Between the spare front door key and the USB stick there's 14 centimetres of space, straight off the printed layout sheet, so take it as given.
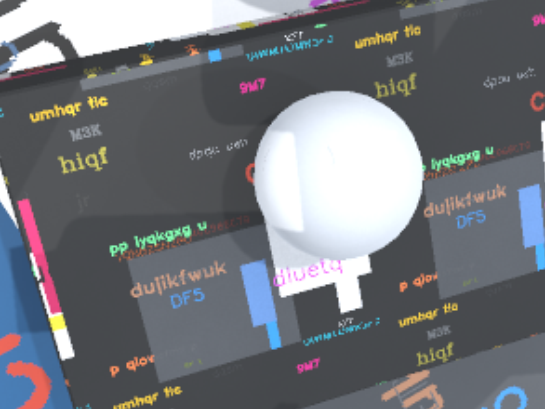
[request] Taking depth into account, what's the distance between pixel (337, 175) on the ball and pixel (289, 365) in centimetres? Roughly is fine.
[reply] About 8 centimetres
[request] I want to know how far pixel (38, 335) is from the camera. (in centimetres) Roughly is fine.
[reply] About 27 centimetres
